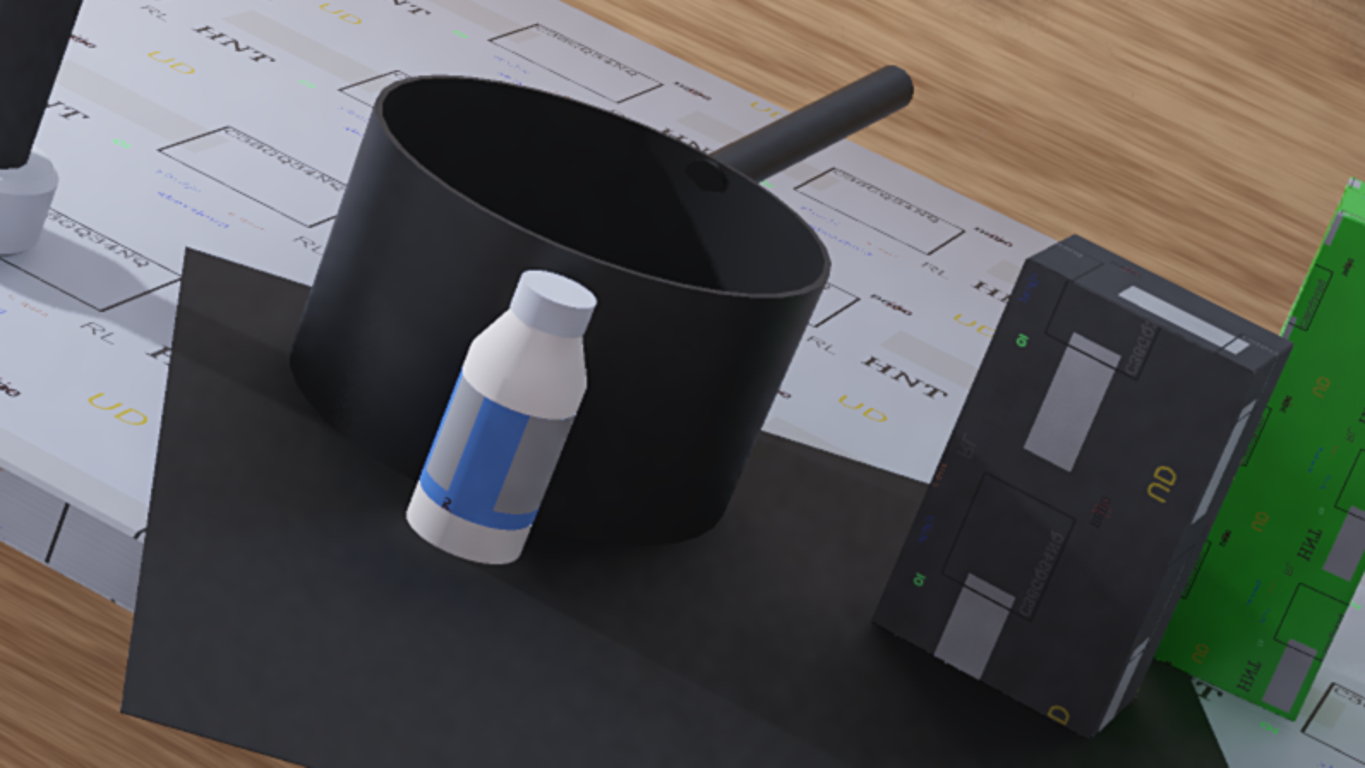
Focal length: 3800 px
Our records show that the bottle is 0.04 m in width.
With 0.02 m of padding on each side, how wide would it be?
0.08 m

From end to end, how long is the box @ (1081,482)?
0.16 m

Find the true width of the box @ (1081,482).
0.1 m

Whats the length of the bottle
0.1 m

